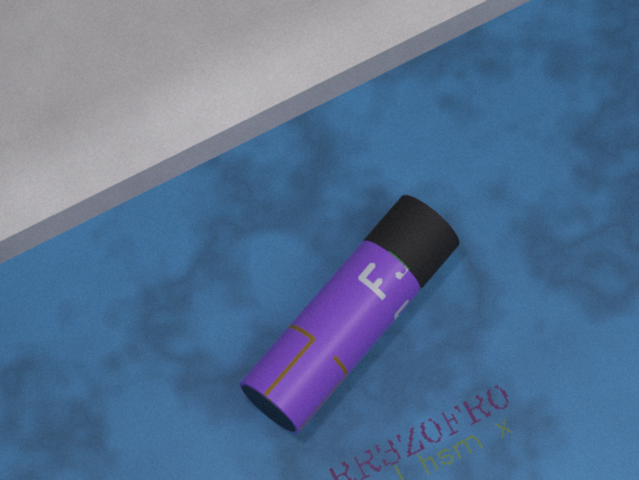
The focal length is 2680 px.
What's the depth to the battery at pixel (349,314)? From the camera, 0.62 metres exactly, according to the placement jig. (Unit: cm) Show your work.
Distance = 62.0 cm (from the question)
No estimate is needed, so the answer is 62.0 cm.
